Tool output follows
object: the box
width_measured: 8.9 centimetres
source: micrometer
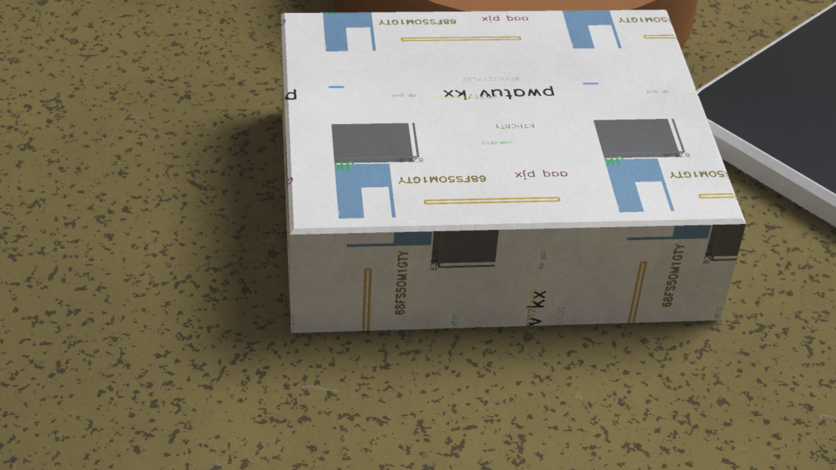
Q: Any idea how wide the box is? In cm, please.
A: 8.9
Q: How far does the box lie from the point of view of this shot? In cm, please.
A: 30.2
